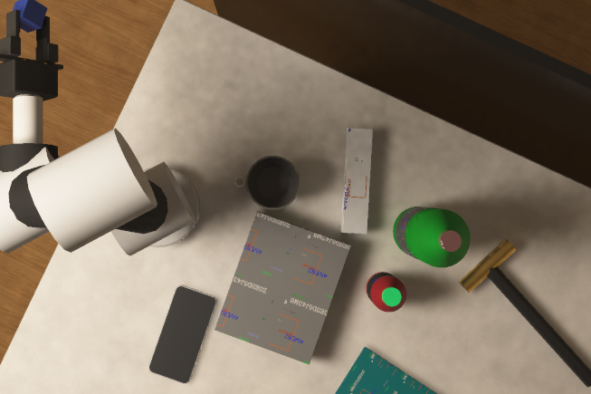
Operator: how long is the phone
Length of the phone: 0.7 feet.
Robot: 0.7 feet.
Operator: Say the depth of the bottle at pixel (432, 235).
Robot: 6.1 feet.
